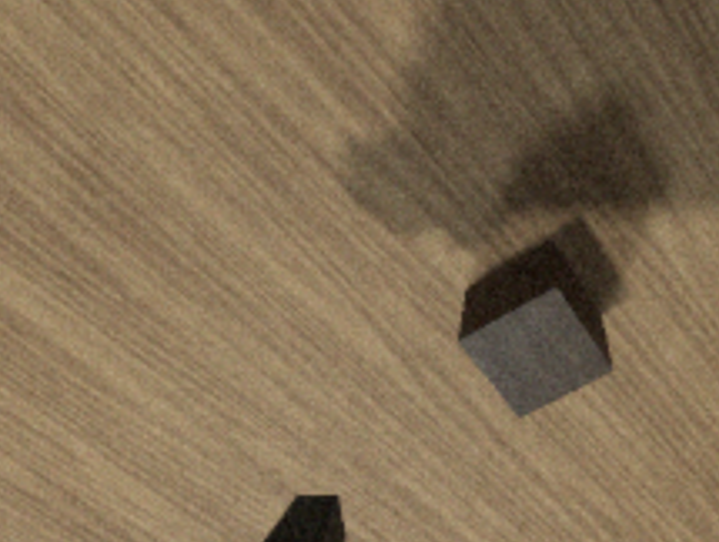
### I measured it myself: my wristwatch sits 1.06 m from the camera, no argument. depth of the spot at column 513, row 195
0.182 m from the camera.

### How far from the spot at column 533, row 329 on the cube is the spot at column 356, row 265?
Approximately 0.06 m.

